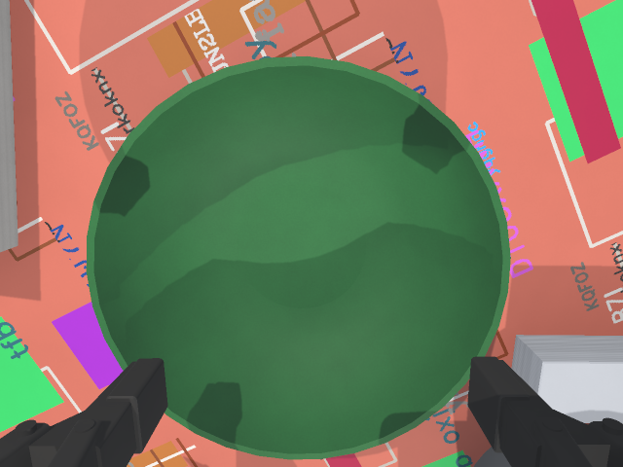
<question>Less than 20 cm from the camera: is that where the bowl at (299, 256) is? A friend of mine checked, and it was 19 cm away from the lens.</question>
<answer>Yes.</answer>
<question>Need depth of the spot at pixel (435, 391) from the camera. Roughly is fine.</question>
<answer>It's 16 cm away.</answer>
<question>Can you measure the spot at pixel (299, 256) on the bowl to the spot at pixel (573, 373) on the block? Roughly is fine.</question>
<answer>13 cm</answer>
